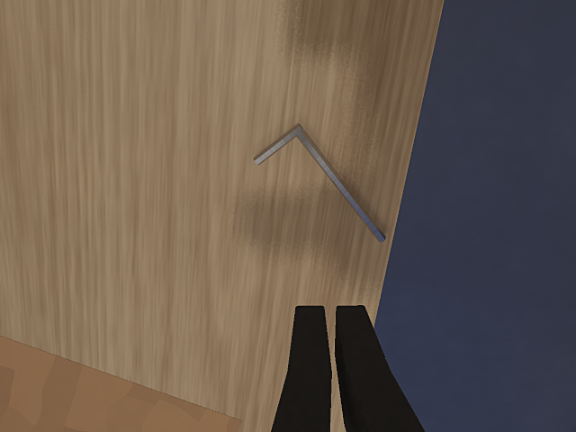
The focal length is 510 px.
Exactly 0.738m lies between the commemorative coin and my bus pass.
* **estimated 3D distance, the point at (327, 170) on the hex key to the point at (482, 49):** 1.025m.
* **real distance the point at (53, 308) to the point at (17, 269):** 0.027m.
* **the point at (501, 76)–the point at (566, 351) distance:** 0.786m.
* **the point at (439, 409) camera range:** 1.467m.
